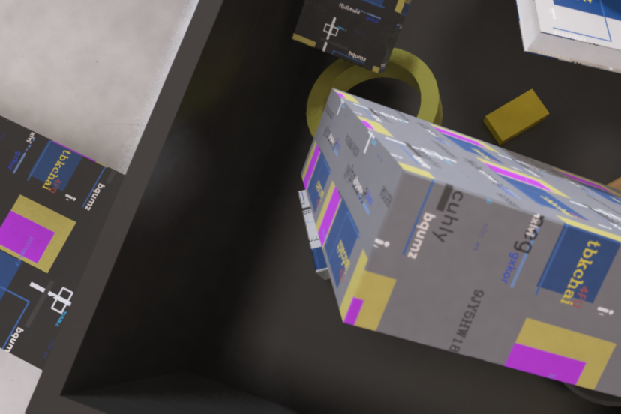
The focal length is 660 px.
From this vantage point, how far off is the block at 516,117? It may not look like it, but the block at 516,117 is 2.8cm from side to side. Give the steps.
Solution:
True size = 2.8 cm (given)
Edge pixels: (507, 102), (524, 130)
Size in pixels = sqrt((524 - 507)**2 + (130 - 102)**2) = 33 px
Depth = focal length * true size / size in pixels = 660 * 2.8 / 33 = 56.0 cm
